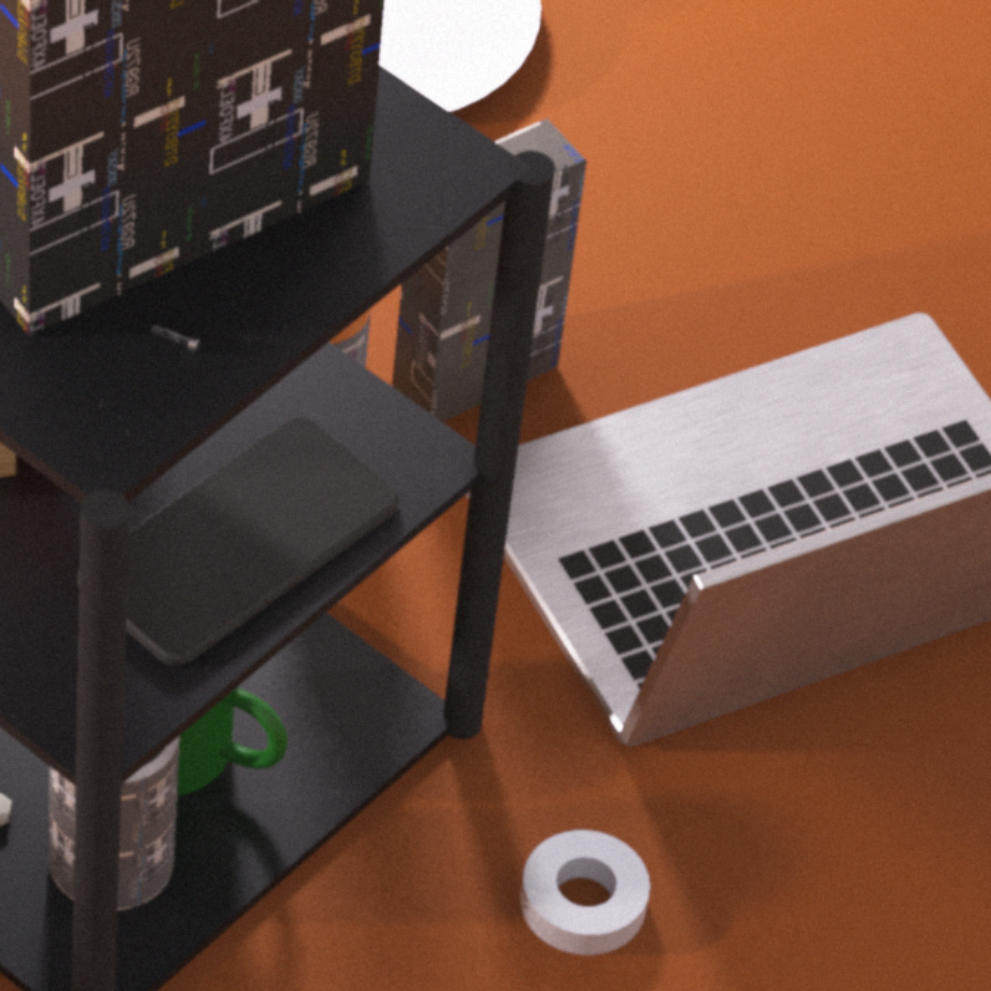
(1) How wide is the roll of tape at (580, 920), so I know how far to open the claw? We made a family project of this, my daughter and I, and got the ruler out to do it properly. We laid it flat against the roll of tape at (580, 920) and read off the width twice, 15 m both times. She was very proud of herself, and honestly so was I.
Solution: I think there's been a mix-up: it looks like 0.07 m, not 15 m.
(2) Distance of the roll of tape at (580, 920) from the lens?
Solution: approx. 2.43 m
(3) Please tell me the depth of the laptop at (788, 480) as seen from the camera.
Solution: approx. 2.63 m
